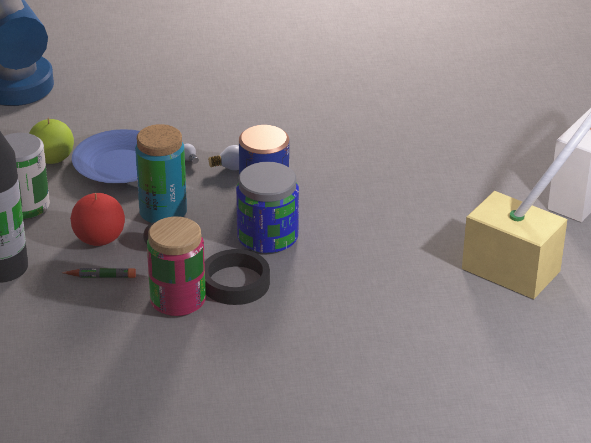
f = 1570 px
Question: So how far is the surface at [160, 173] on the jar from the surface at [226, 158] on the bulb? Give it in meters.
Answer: 0.18

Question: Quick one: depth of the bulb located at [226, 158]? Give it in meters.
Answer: 2.39

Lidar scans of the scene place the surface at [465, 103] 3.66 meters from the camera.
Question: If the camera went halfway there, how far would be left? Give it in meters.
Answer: 1.83

